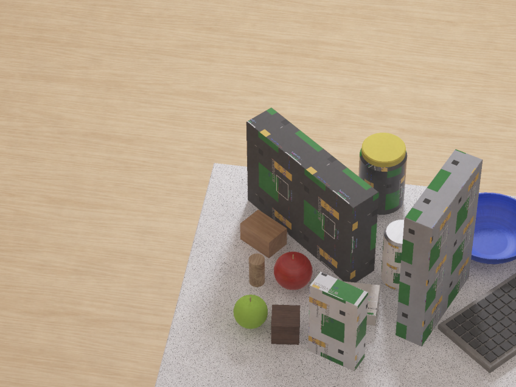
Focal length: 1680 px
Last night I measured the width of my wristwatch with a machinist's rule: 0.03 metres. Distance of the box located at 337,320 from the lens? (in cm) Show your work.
True size ≈ 10.1 cm
Edges: (308, 319), (365, 323)
Size in the image = √((365 − 308)² + (323 − 319)²) = 57 px
Depth = focal length × true size / size in the image = 1680 × 10.1 / 57 = 297.7 cm
